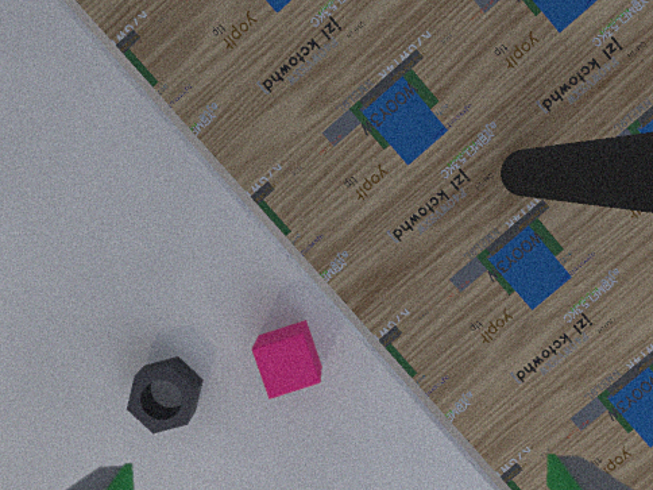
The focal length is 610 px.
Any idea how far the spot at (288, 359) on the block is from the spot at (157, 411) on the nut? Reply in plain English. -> Estimated: 6.4cm.
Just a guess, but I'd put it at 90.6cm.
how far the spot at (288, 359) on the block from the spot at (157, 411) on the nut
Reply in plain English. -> About 6.4cm, straight-line.
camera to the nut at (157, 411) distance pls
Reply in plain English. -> Roughly 26cm.
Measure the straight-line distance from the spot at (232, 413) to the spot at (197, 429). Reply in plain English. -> It's about 1.7cm.
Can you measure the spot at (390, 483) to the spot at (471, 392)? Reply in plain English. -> About 98.9cm, straight-line.
